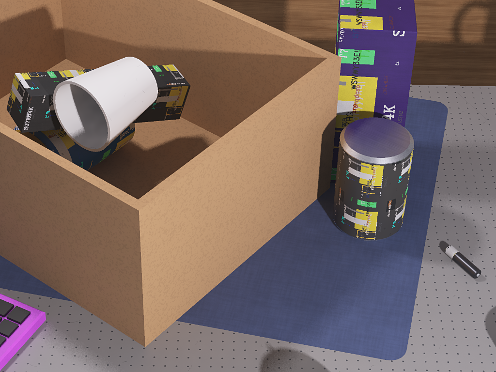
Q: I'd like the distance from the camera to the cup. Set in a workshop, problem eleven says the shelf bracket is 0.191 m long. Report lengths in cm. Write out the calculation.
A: Real span: about 6.7 cm
Endpoints: (95, 69), (120, 133)
Span in the image = sqrt((120 - 95)^2 + (133 - 69)^2) = 69 px
Focal length: about 1200 px
Distance from the camera = focal length * real span / span in the image = 1200 * 6.7 / 69 = 116.5 cm
